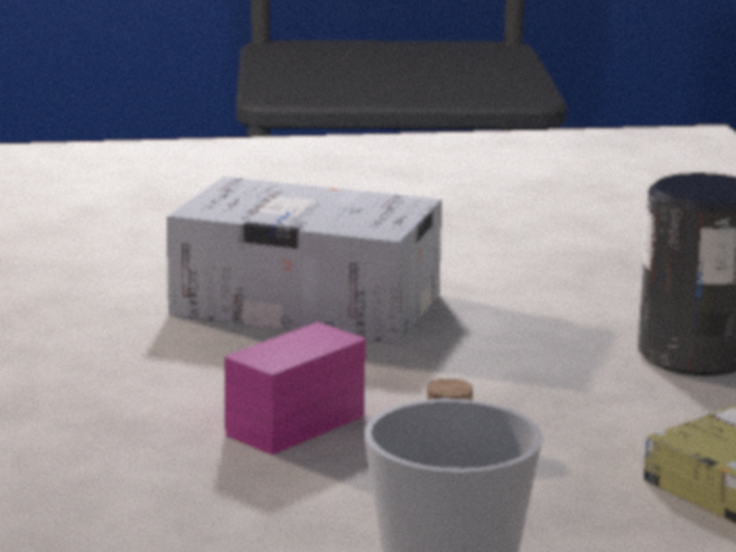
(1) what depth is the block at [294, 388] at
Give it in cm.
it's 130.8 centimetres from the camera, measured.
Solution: 130.8 centimetres
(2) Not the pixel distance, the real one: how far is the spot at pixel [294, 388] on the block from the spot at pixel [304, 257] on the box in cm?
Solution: 22.2 centimetres
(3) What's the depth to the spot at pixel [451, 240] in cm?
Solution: 176.2 centimetres
